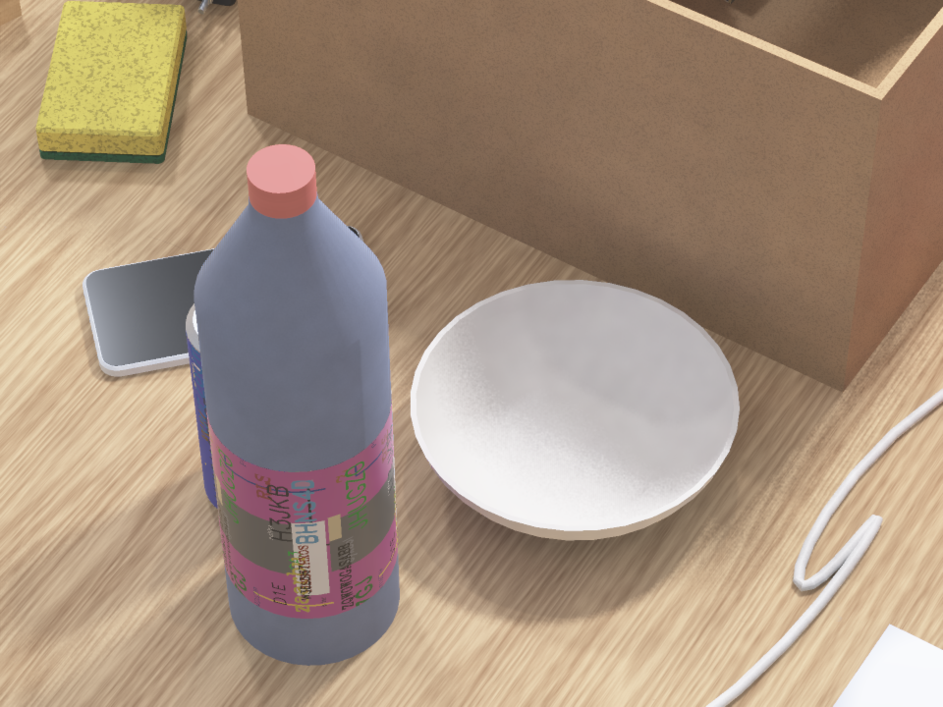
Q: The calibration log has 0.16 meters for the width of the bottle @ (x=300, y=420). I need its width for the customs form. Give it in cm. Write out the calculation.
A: True size ≈ 16.0 cm (given)
So the width is 16.0 cm.
